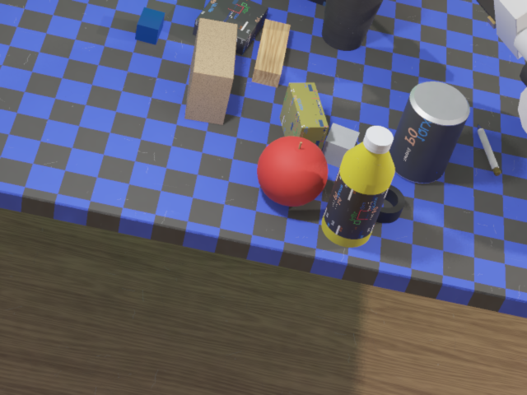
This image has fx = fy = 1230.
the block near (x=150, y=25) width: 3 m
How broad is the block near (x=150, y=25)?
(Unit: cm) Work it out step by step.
3 m can't be right, so I'll go by the picture.
Depth ≈ 158.1 cm
Edges: (137, 22), (162, 29)
Apparent size = √((162 - 137)² + (29 - 22)²) = 26 px
Physical size = depth × apparent size / focal length = 158.1 × 26 / 1230 = 3.3 cm
